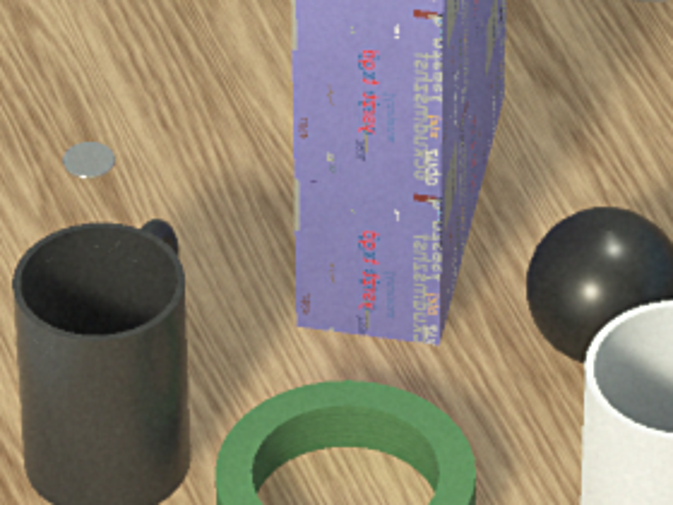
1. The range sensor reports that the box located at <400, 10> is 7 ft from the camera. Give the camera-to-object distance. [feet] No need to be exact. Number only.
7
